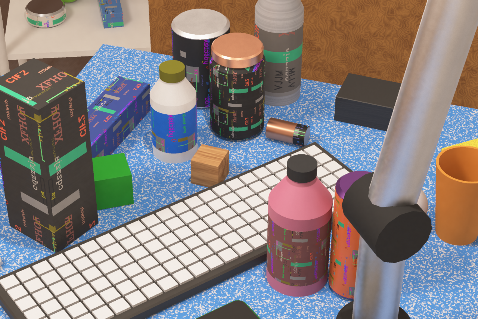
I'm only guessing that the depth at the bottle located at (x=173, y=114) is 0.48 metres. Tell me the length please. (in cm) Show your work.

Depth ≈ 128.8 cm
Edge pixels: (171, 60), (175, 163)
Size in pixels = √((175 − 171)² + (163 − 60)²) = 103 px
Focal length ≈ 1090 px
Physical size = depth × size in pixels ÷ focal length = 128.8 × 103 ÷ 1090 = 12.2 cm
